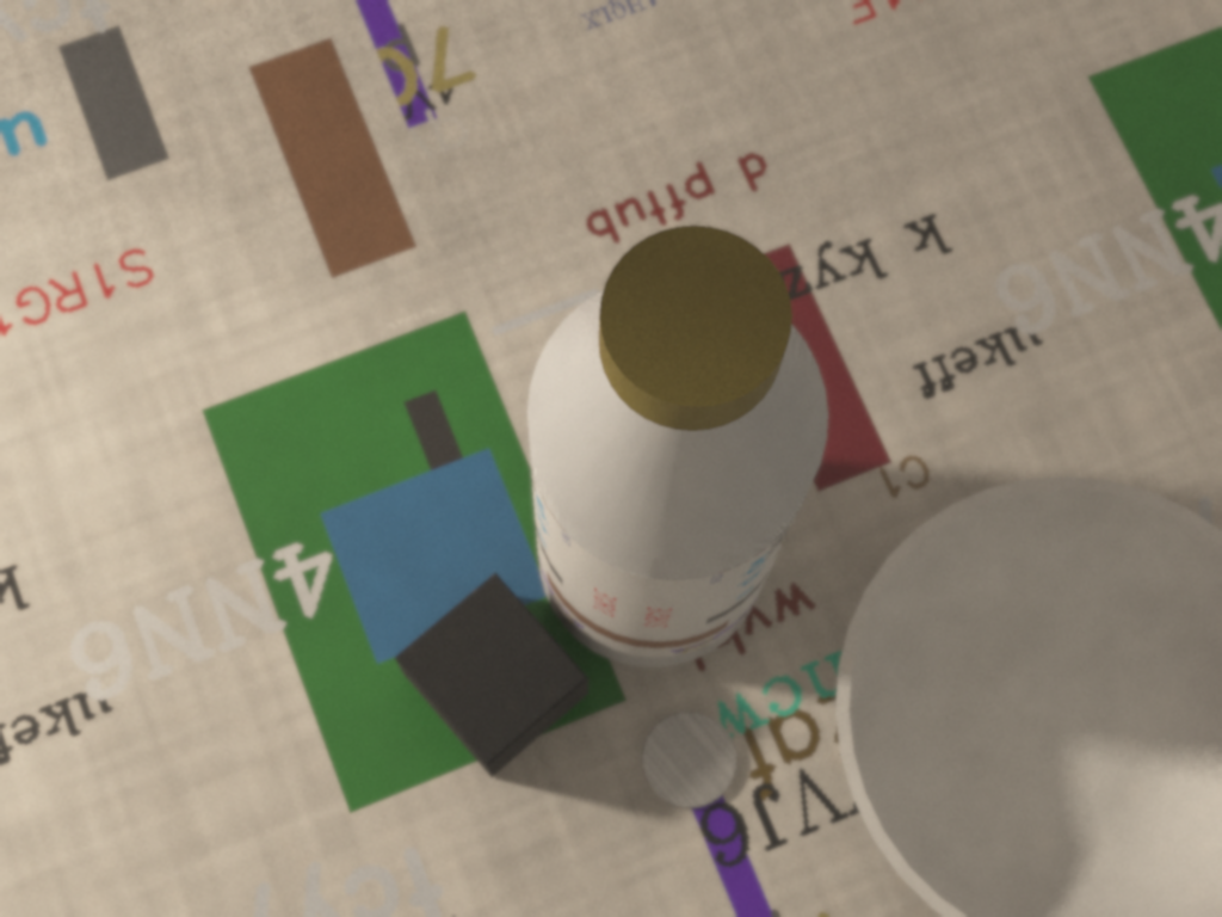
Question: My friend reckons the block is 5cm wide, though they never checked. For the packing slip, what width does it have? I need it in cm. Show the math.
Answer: Distance ≈ 41.5 cm
Endpoints: (442, 718), (545, 629)
Size in pixels = √((545 − 442)² + (718 − 629)²) = 136 px
Focal length ≈ 1840 px
Real size = distance × size in pixels ÷ focal length = 41.5 × 136 ÷ 1840 = 3.1 cm
